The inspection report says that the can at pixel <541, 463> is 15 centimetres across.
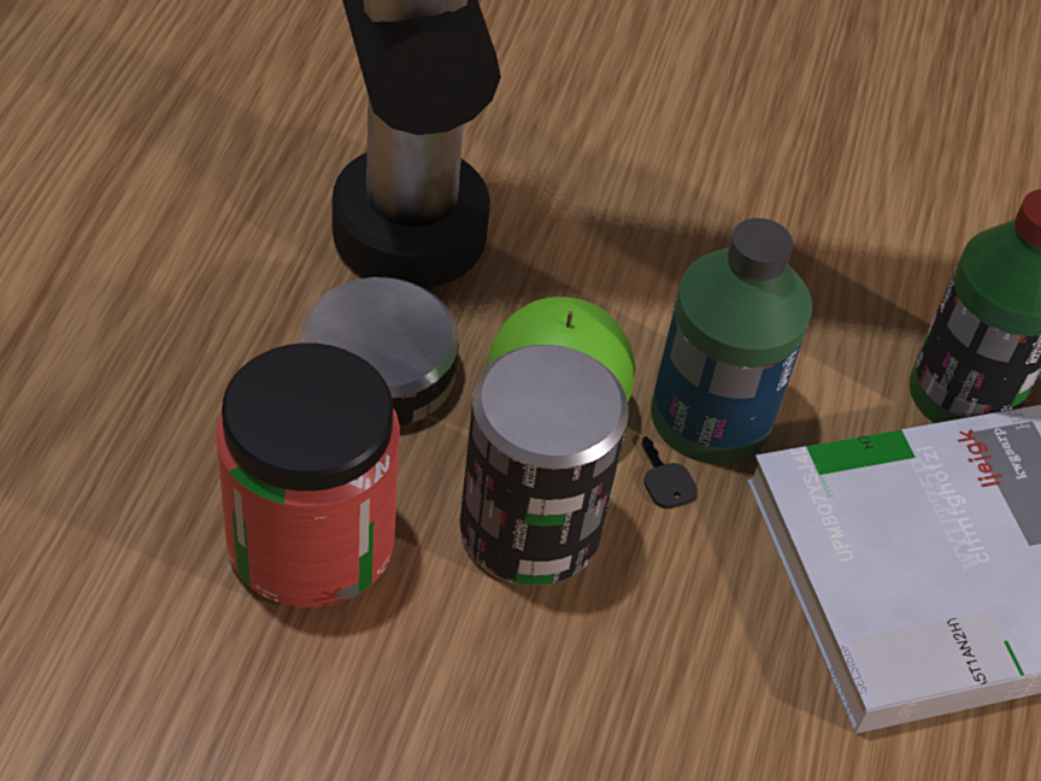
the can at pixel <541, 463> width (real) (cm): 15
